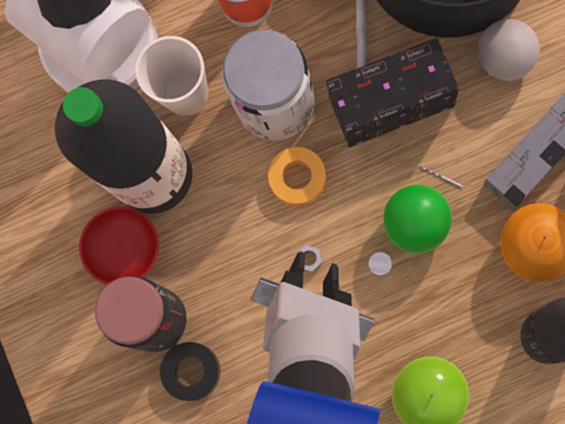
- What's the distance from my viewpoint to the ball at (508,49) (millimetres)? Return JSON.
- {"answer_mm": 1217}
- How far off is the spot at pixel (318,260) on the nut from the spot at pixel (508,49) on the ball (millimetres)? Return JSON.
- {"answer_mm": 303}
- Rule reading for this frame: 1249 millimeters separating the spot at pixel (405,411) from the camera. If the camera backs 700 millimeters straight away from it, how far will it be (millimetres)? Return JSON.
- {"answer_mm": 1949}
